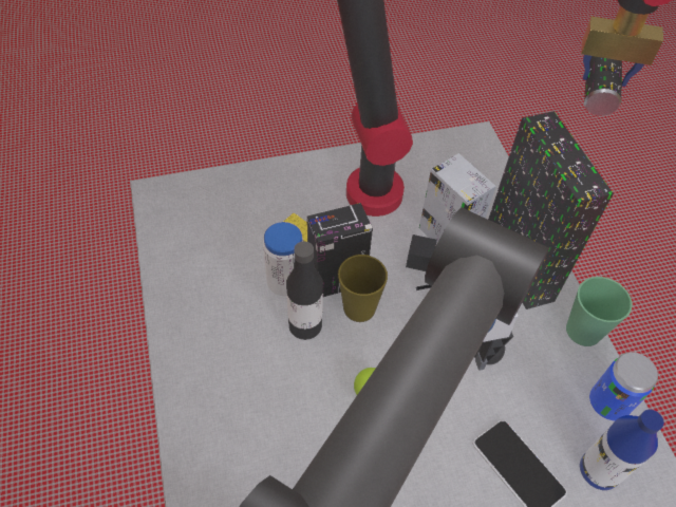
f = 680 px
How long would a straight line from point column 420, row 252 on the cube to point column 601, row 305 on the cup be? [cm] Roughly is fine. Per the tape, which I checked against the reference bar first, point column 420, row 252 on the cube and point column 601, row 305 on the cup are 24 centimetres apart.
24 centimetres.
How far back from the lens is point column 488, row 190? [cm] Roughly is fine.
About 86 centimetres.
